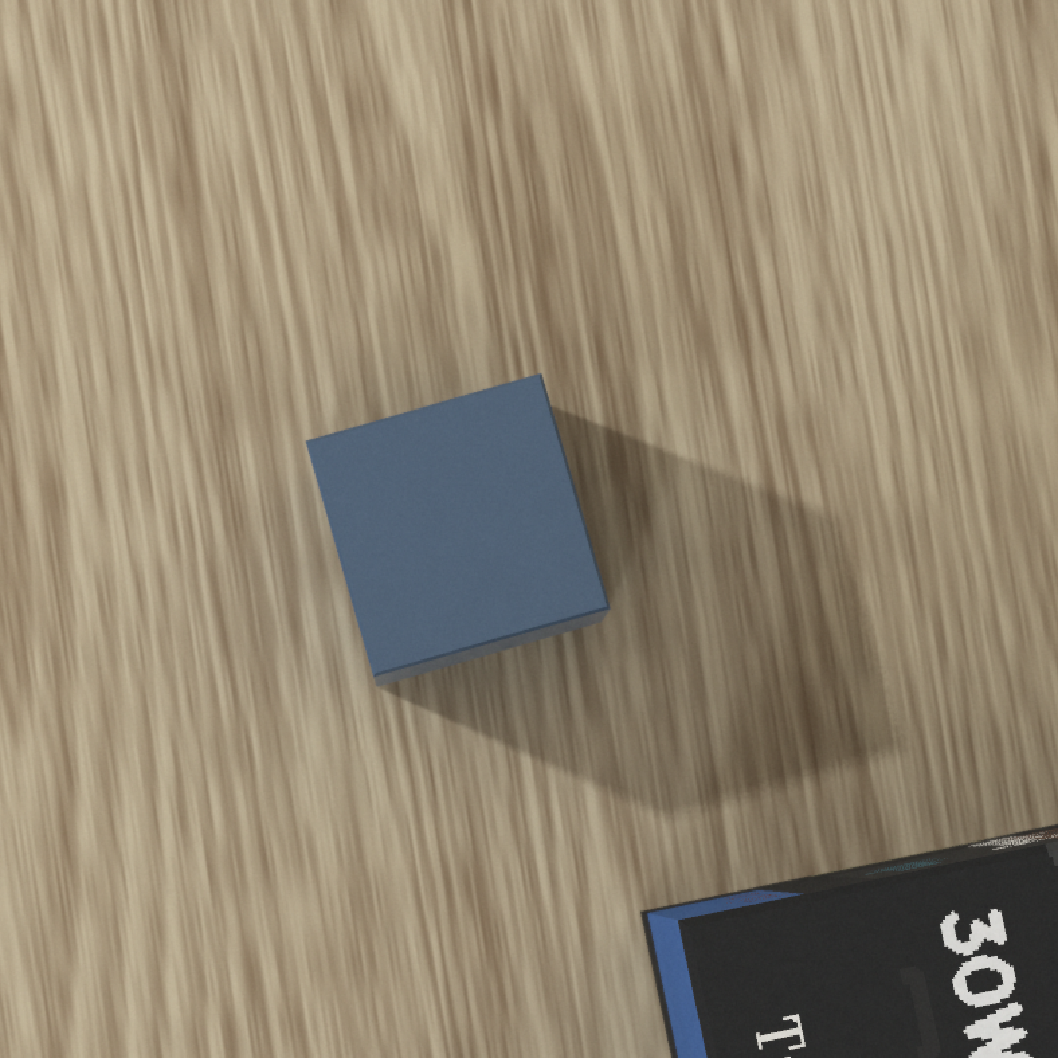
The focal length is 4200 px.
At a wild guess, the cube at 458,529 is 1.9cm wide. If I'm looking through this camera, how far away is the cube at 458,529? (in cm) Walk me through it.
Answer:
Physical span ≈ 2.6 cm
Edges: (342, 563), (576, 495)
Span in the image = √((576 - 342)² + (563 - 495)²) = 244 px
Depth = focal length · physical span / span in the image = 4200 · 2.6 / 244 = 44.8 cm
